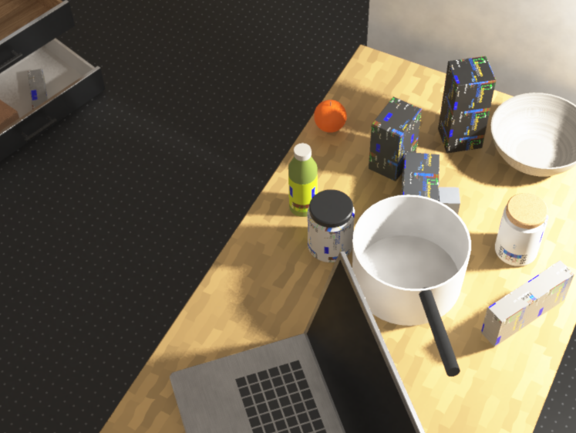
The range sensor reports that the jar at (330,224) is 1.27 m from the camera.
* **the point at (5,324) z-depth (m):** 1.94
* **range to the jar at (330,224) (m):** 1.27
